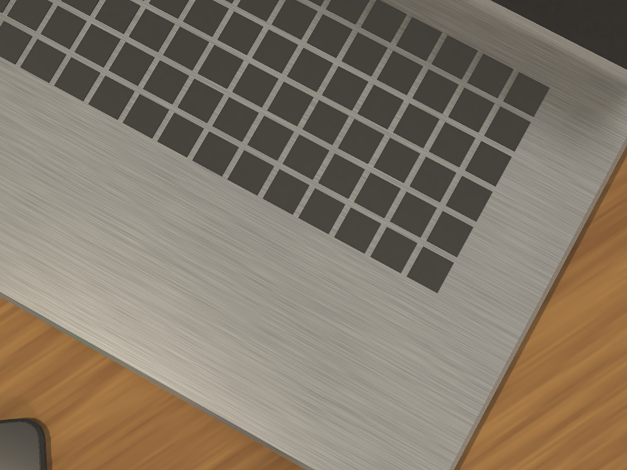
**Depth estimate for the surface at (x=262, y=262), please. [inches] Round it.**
25 in

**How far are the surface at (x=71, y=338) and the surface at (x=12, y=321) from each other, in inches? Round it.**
1 in

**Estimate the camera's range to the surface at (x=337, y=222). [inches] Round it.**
26 in

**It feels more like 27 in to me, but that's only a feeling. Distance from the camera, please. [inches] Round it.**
26 in

